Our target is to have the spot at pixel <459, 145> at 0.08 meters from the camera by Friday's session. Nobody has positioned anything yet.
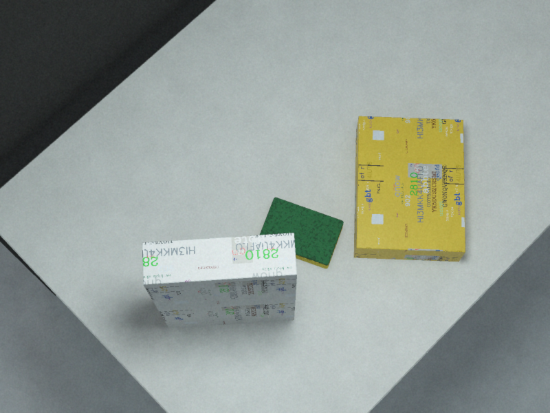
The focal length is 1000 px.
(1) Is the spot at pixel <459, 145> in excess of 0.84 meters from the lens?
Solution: yes
